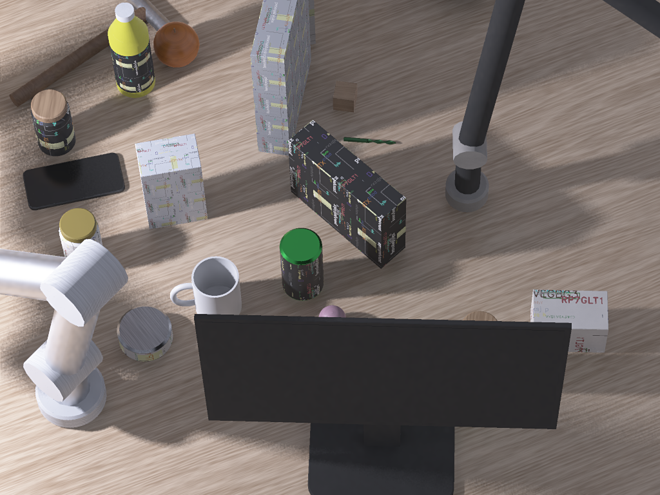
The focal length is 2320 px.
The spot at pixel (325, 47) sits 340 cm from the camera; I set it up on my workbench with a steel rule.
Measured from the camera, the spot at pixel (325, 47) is 340 cm away.
